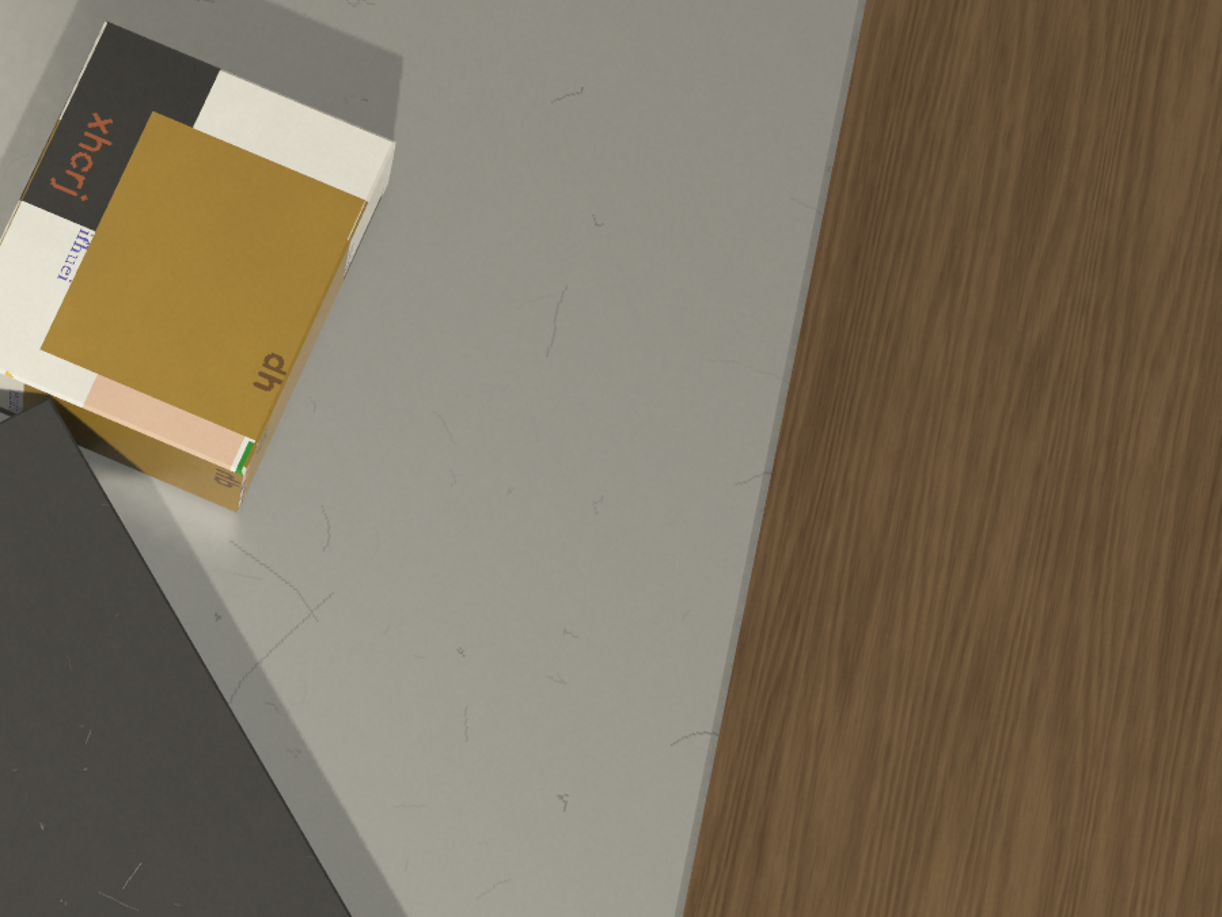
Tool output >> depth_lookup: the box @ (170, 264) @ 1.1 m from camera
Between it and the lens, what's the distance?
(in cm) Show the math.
Depth ≈ 110.0 cm (as stated)
No estimate is needed, so the answer is 110.0 cm.
